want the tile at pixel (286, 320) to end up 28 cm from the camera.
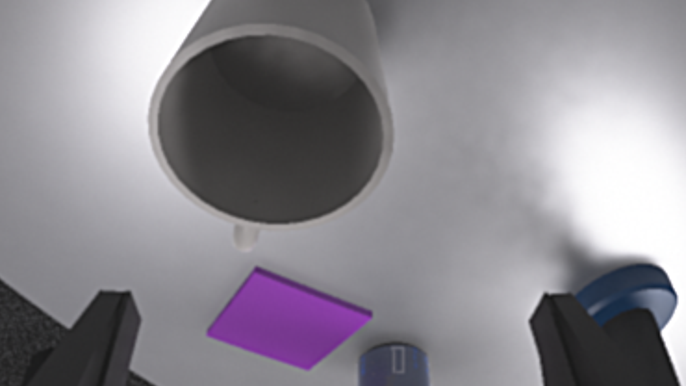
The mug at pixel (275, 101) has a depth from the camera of 21.5 cm.
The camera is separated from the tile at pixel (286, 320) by 31.7 cm.
